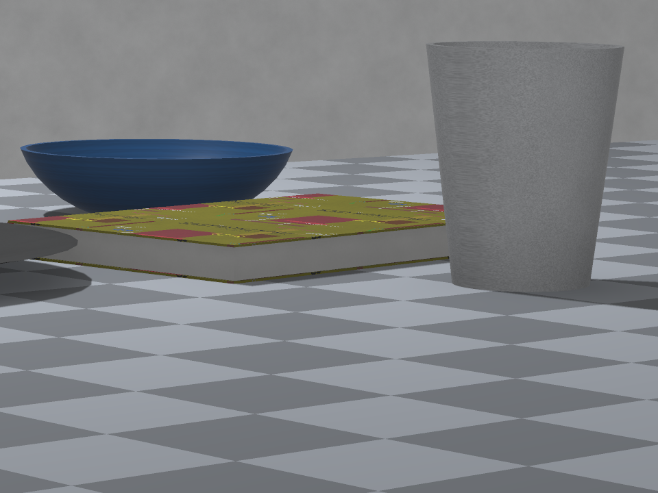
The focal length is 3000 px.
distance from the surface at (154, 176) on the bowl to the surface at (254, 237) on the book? 0.2 m
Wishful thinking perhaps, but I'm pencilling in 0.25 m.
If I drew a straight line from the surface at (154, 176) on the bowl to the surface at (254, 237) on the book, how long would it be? 0.2 m
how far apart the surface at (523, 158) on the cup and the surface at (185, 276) 0.15 m
